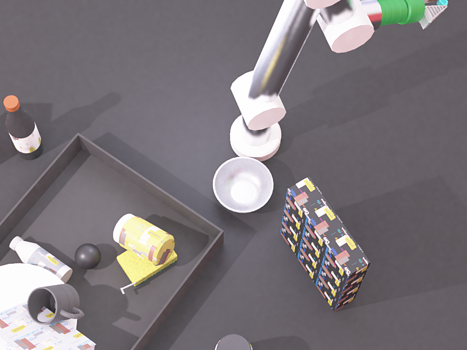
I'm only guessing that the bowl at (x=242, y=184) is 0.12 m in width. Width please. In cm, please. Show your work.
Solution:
Depth ≈ 219.4 cm
Opposite edges: (222, 205), (263, 164)
Span in the image = sqrt((263 - 222)^2 + (205 - 164)^2) = 58 px
Focal length ≈ 980 px
True span = depth * span in the image / focal length = 219.4 * 58 / 980 = 13.0 cm
